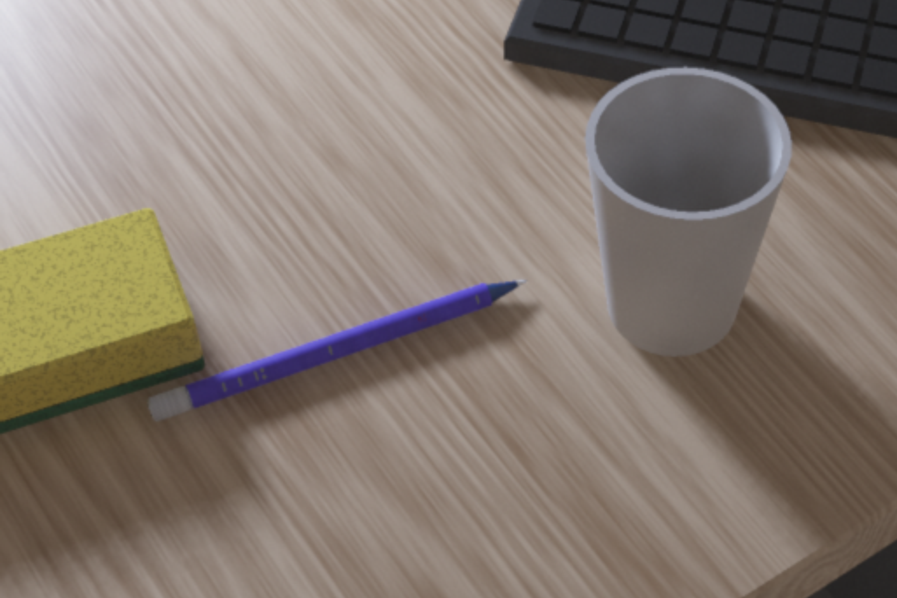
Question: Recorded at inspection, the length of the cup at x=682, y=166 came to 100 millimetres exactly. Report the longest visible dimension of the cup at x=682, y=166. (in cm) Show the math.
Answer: Physical size = 10.0 cm, as given
So the length is 10.0 cm.
